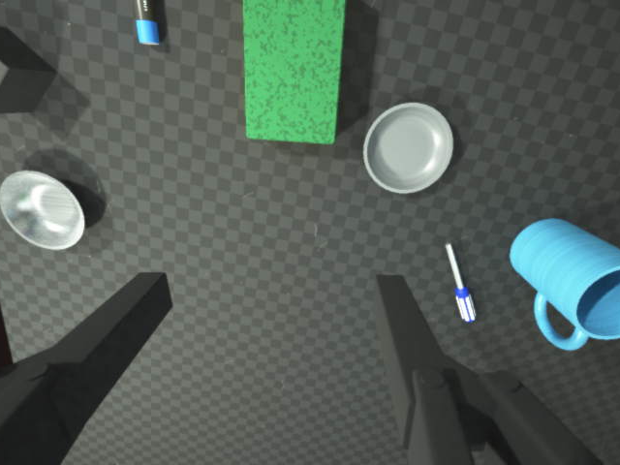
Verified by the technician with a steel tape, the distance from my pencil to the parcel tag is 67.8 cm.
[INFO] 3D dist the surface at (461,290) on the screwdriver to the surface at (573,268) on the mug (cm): 10.3
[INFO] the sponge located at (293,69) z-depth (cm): 24.2
